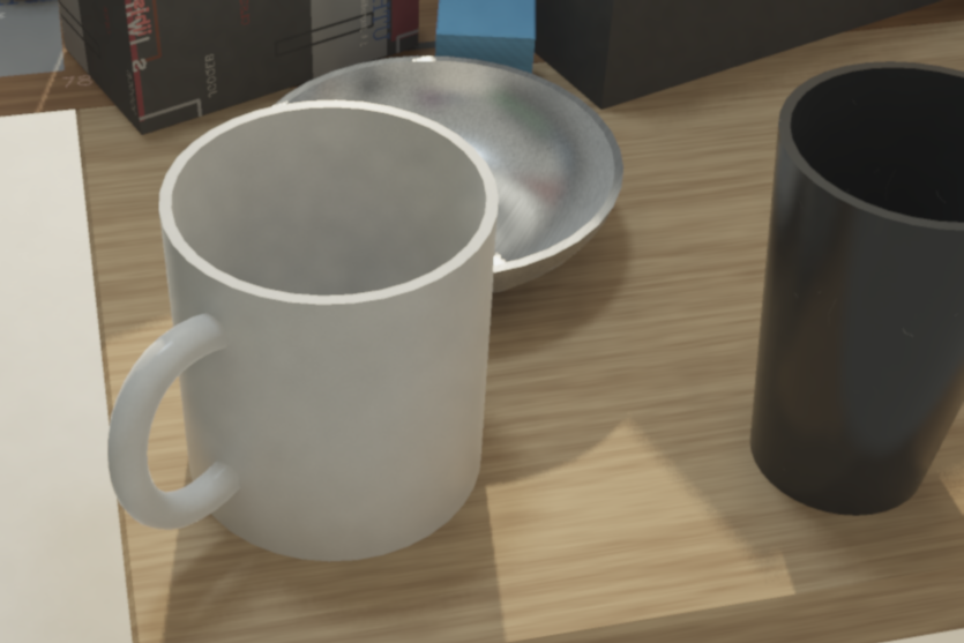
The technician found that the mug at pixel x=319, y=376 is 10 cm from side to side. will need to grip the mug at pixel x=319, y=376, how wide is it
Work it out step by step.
Actual size ≈ 10.0 cm (given)
Answer: 10.0 cm
